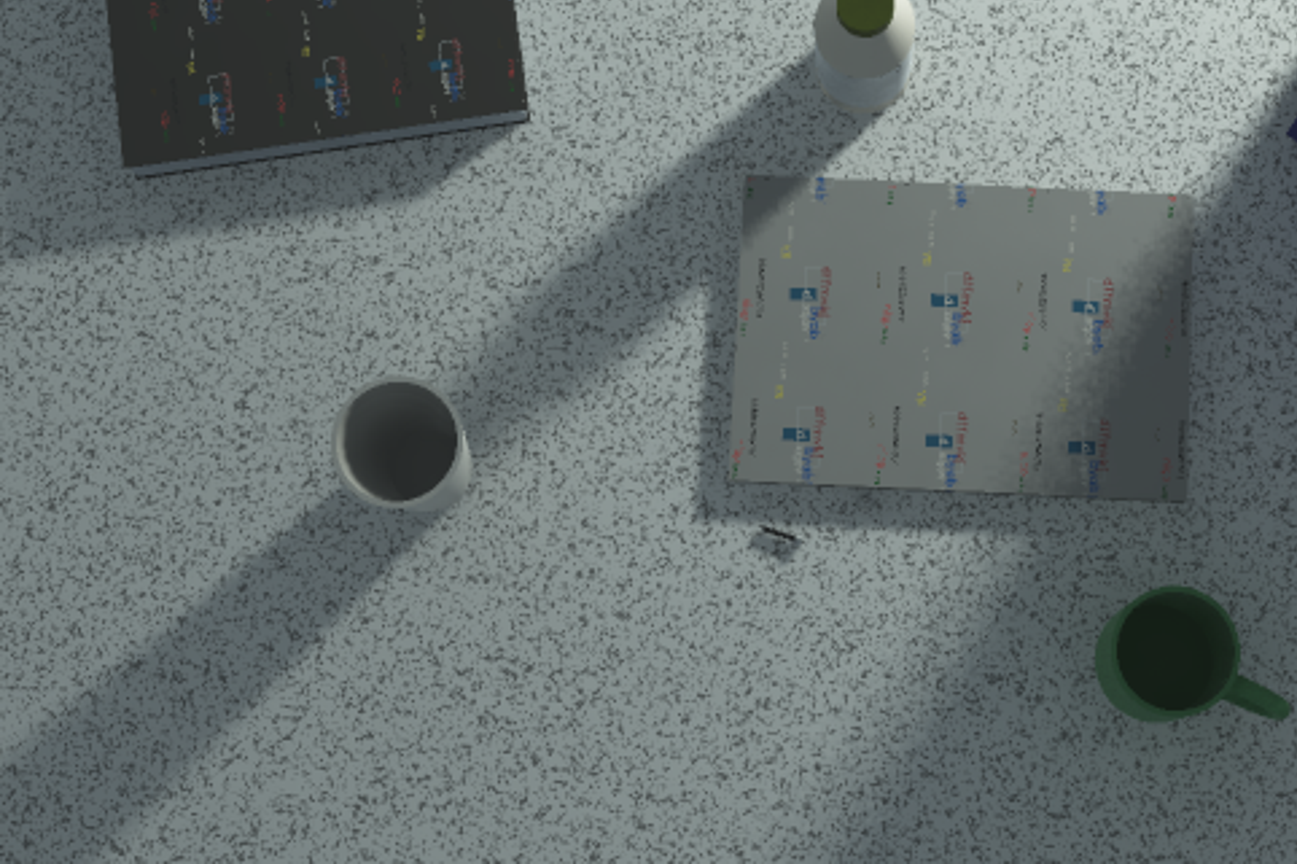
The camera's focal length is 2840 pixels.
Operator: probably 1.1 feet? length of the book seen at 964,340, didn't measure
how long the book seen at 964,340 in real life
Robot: about 0.8 feet
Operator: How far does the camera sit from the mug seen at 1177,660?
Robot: about 5 feet
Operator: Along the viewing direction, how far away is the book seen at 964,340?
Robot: about 5.1 feet
